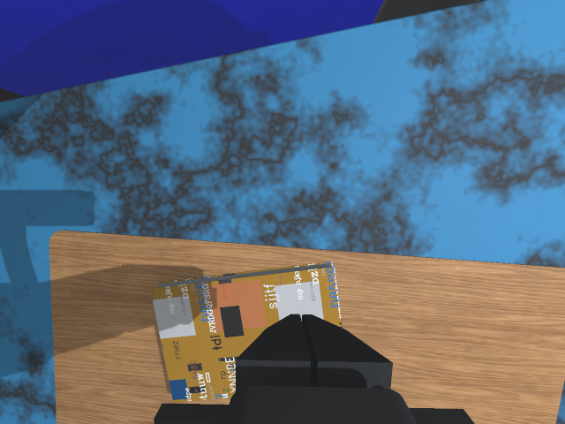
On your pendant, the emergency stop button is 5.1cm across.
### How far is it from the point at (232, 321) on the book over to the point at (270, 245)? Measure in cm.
7.9cm.

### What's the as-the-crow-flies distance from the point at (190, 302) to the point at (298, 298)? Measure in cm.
10.2cm.

